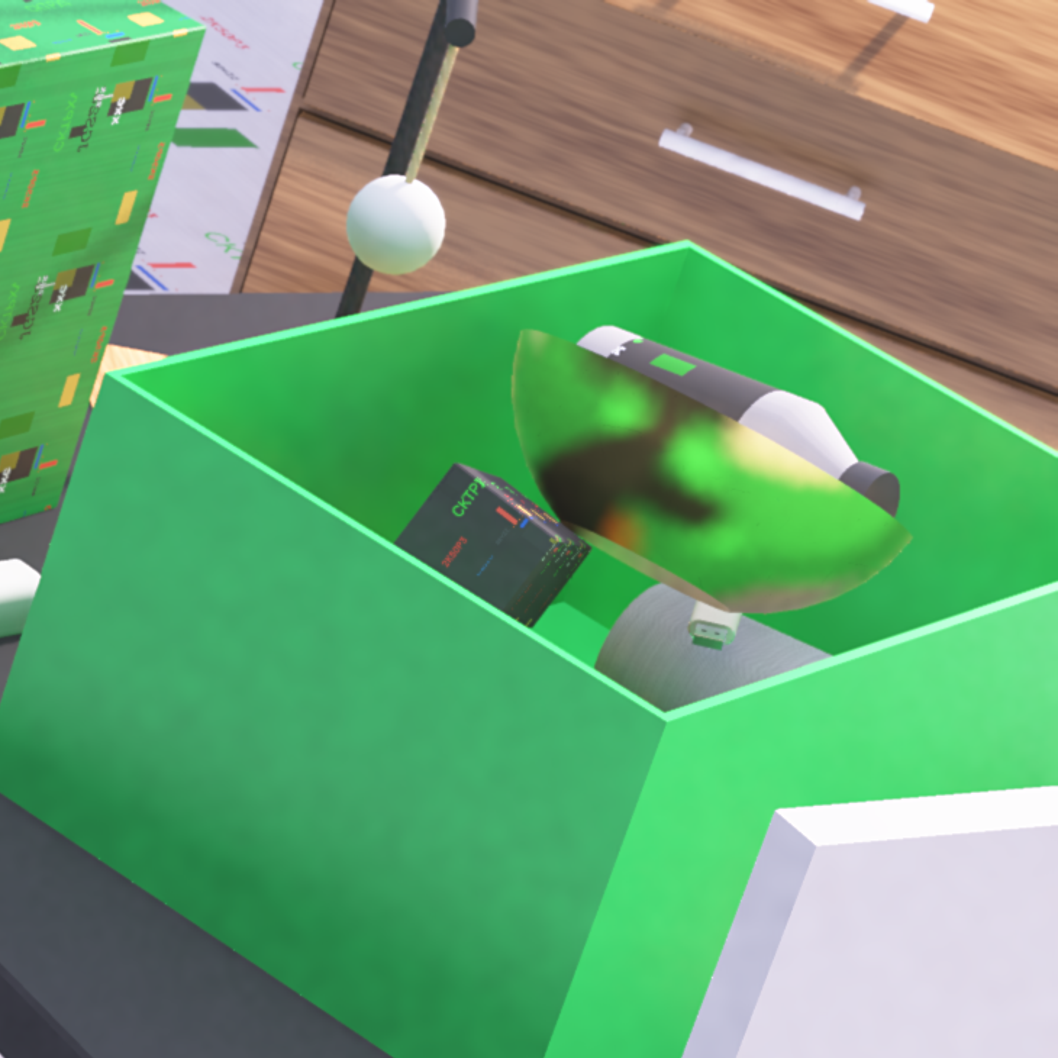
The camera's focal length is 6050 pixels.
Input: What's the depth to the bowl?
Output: 2.23 m
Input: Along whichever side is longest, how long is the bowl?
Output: 0.15 m
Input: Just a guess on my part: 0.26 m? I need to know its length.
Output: 0.15 m
